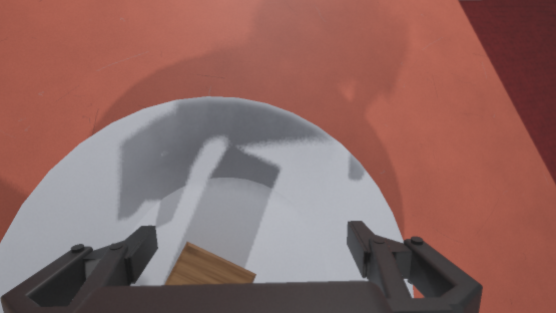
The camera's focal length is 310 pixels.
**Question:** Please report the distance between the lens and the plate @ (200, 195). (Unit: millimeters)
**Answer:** 170

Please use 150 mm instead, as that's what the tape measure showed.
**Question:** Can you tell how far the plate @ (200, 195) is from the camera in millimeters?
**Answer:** 150

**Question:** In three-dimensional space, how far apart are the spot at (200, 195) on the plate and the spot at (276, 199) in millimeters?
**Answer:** 38

